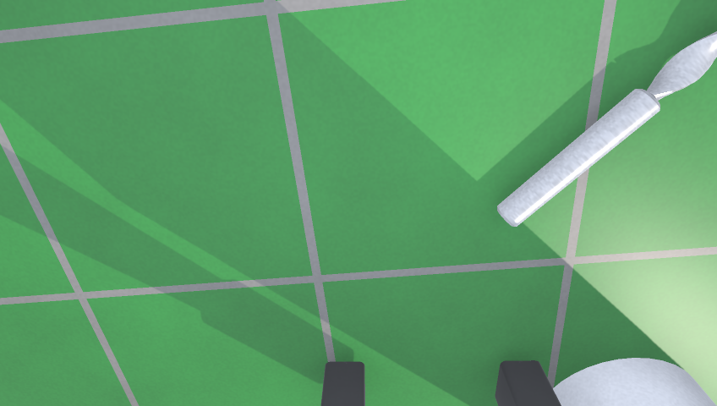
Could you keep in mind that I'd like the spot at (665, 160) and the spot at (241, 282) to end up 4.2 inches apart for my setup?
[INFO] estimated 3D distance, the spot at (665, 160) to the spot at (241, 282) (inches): 3.6
